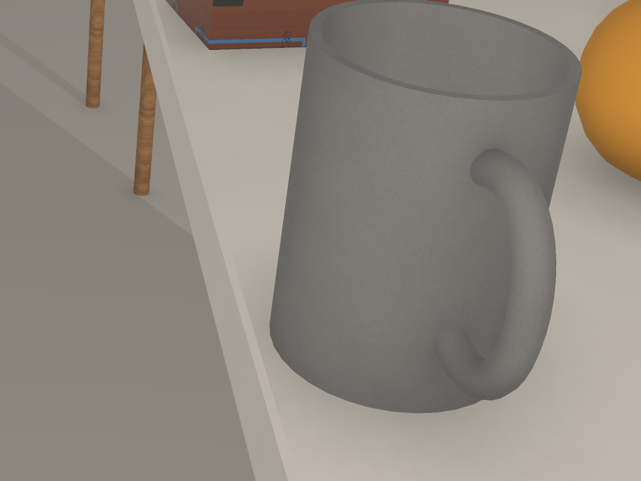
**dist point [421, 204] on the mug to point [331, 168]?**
Approx. 1 inch

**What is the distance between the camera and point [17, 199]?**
Approx. 85 inches

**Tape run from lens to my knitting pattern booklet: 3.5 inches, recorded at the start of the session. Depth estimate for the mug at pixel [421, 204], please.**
Approx. 12.1 inches

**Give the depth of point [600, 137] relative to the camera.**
Approx. 18.5 inches

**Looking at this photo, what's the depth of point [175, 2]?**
Approx. 23 inches

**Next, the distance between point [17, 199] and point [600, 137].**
Approx. 70.9 inches

